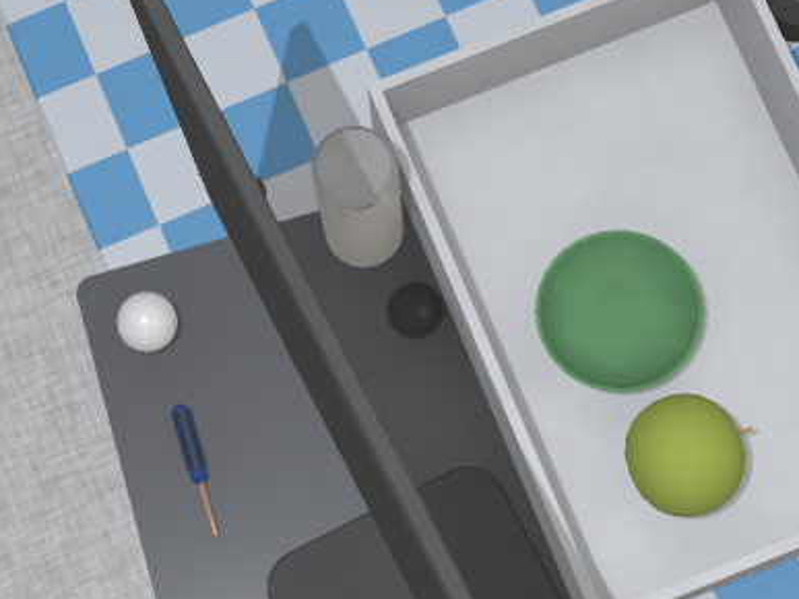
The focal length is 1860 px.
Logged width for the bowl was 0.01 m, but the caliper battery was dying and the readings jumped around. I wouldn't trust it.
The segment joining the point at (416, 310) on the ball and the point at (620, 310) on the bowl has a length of 0.14 m.
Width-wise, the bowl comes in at 0.11 m.
